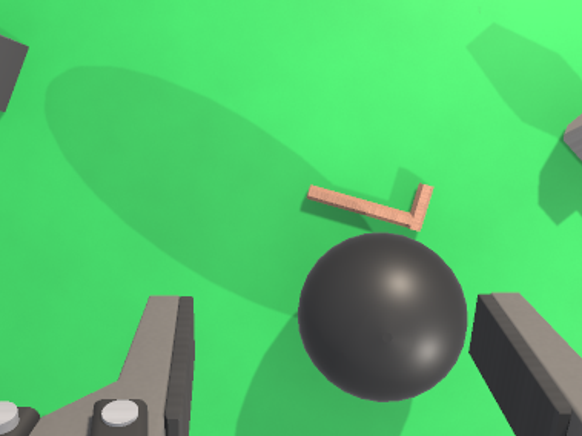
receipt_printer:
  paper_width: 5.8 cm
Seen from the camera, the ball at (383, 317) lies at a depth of 24 cm.
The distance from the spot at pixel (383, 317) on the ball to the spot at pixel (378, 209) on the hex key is 6.9 cm.
